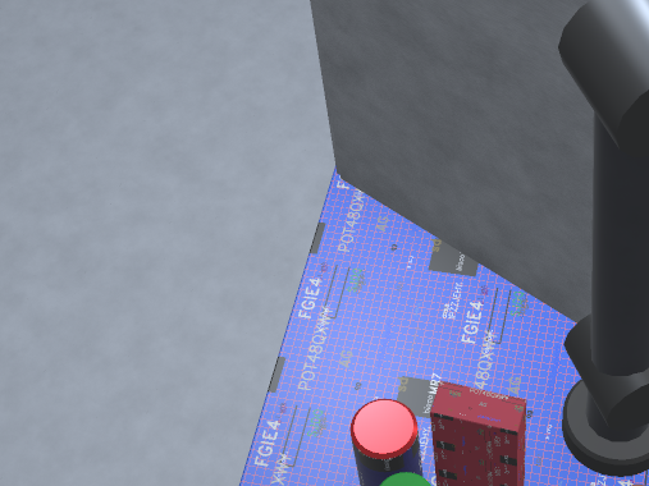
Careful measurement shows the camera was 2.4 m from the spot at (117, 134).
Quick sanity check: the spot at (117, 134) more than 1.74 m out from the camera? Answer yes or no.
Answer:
Yes.
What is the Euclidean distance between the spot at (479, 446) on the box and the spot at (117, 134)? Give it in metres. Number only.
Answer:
1.38
